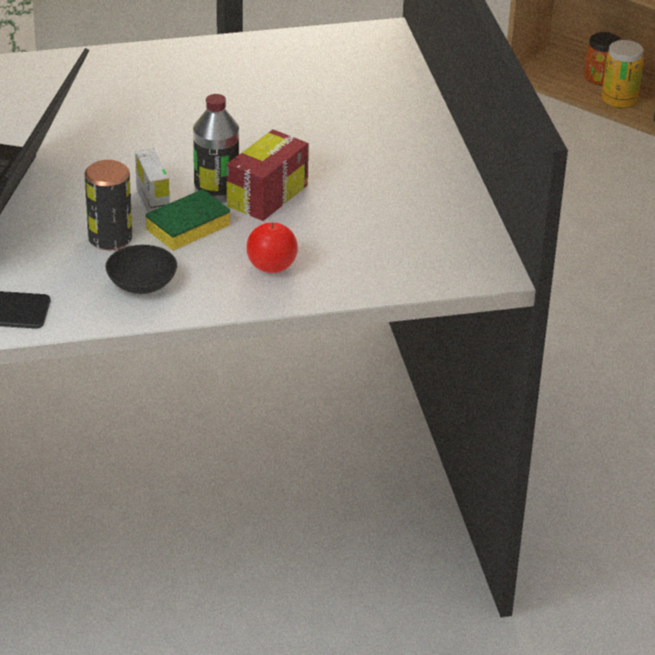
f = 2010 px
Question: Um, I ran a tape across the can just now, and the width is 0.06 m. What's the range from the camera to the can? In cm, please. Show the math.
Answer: True span = 6.0 cm, as given
Endpoints: (87, 205), (130, 203)
Span in the image = √((130 − 87)² + (205 − 203)²) = 43 px
Distance from the camera = focal length × true span ÷ span in the image = 2010 × 6.0 ÷ 43 = 280.5 cm
